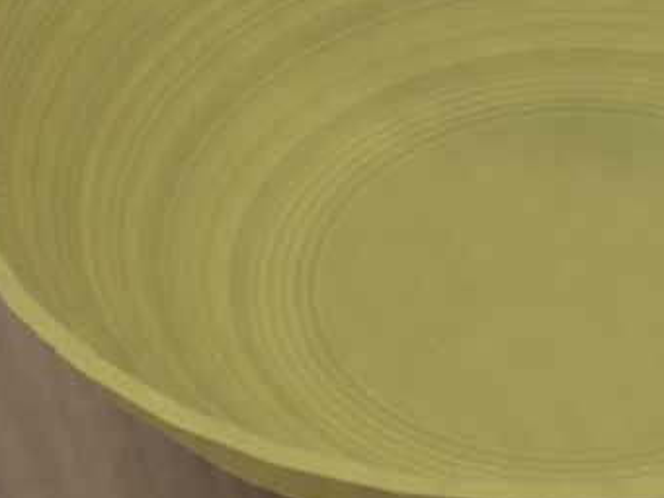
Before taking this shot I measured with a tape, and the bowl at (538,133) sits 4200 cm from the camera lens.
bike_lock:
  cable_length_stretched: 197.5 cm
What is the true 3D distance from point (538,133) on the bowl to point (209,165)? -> about 5.2 cm
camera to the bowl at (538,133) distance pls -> It looks closer to 44.1 cm, so I'd double-check that 4200 cm.
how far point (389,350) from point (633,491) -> about 8.7 cm
